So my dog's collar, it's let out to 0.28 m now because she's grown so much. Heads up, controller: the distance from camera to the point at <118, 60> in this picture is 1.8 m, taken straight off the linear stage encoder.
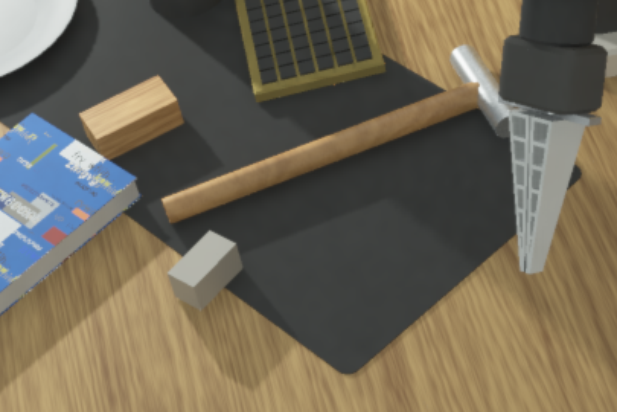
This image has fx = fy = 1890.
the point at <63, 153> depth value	1.69 m
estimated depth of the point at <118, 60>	1.8 m
